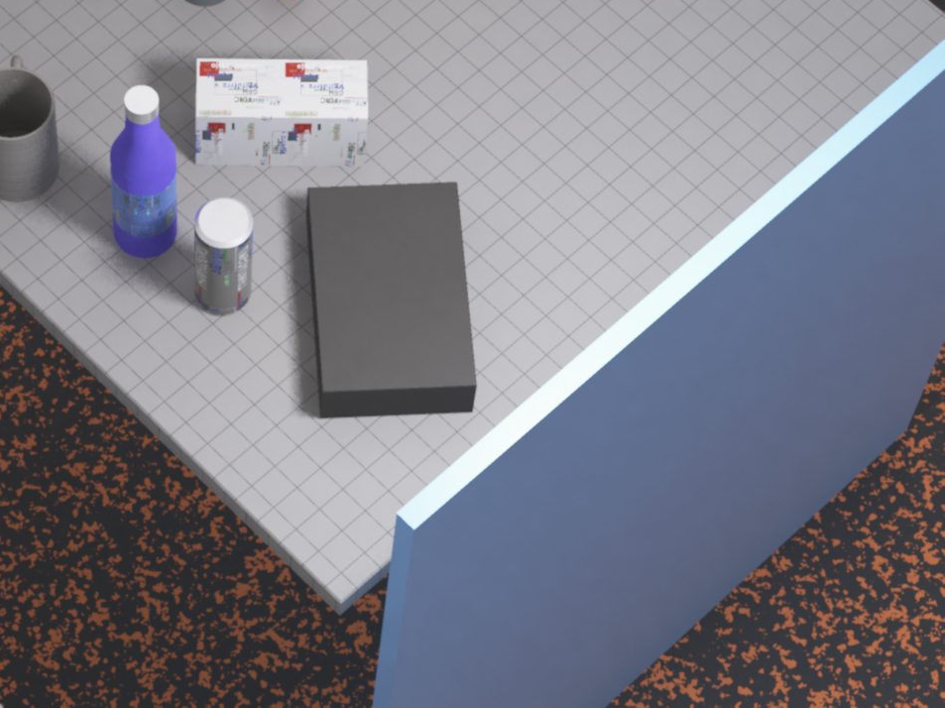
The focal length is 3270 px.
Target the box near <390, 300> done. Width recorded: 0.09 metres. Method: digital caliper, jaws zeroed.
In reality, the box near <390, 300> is 0.09 metres wide.
